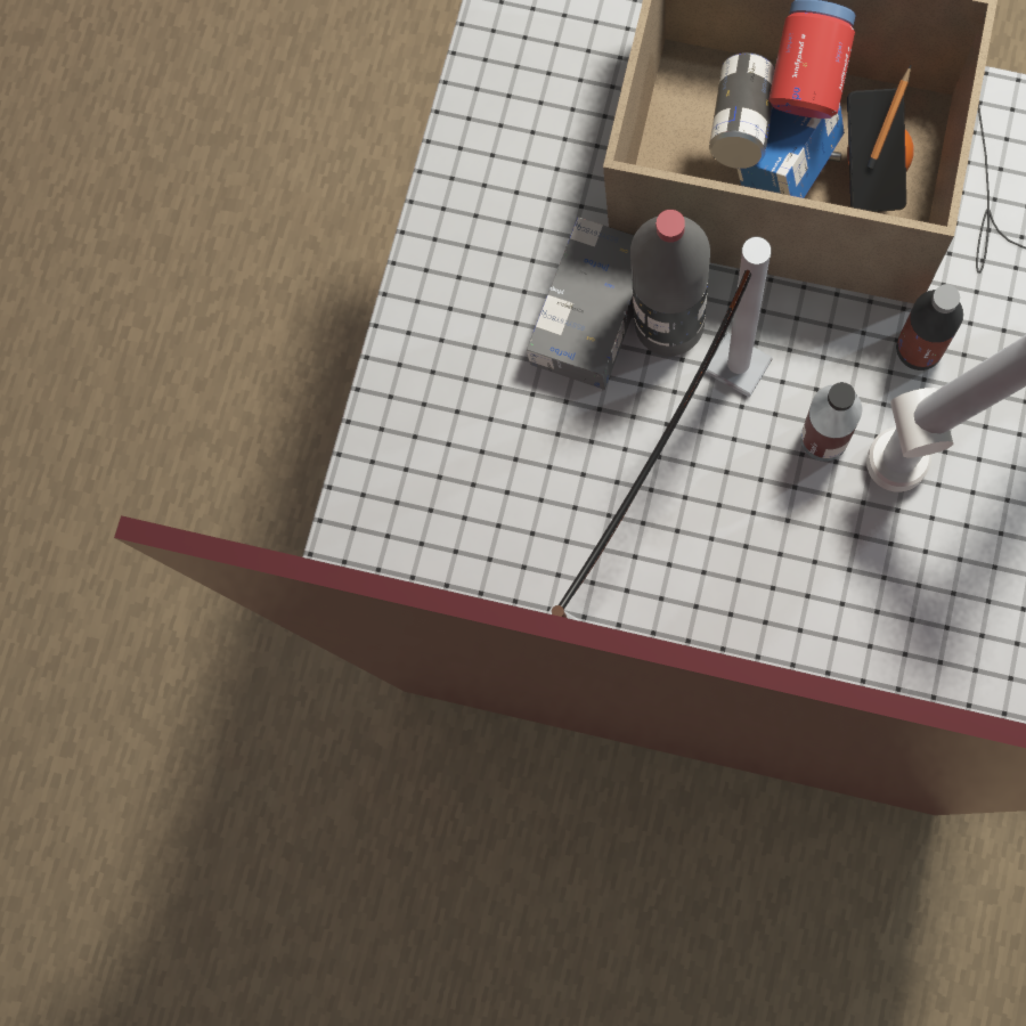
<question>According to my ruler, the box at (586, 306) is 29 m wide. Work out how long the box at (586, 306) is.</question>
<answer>0.2 m</answer>
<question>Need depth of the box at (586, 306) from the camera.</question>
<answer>1.8 m</answer>
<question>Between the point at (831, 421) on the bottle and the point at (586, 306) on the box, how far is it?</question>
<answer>0.3 m</answer>
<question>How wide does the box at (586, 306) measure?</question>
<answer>Roughly 0.1 m. The 29 m figure must have the wrong number or unit.</answer>
